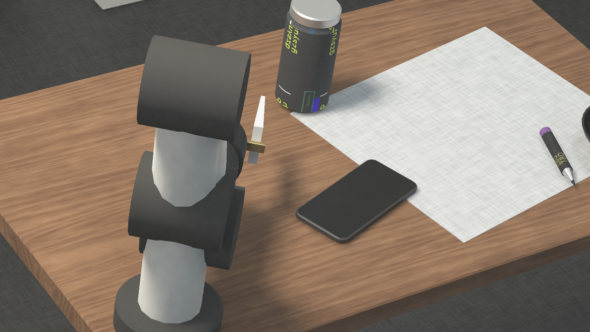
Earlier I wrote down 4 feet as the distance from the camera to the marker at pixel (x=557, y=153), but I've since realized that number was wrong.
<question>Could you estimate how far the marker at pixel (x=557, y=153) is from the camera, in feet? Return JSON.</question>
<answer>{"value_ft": 8.8}</answer>
